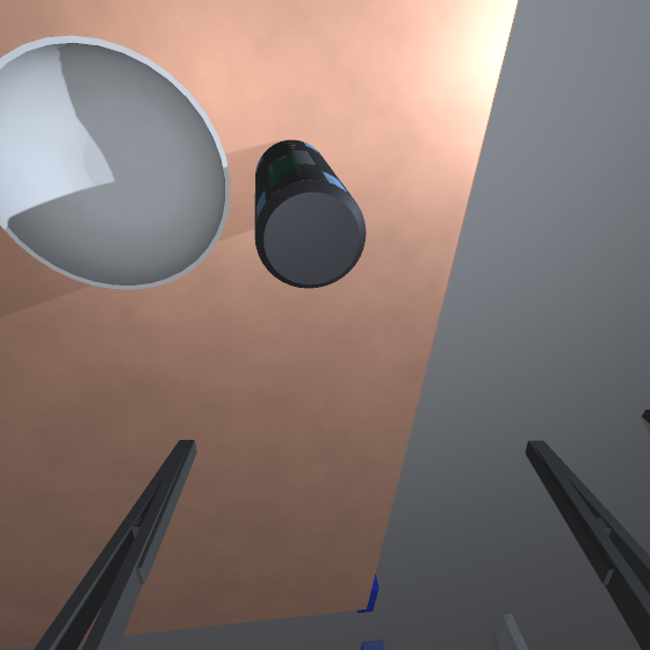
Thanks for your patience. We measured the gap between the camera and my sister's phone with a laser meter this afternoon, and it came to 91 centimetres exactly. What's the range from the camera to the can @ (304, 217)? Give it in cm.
19 centimetres
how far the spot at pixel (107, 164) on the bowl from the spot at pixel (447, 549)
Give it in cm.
254 centimetres
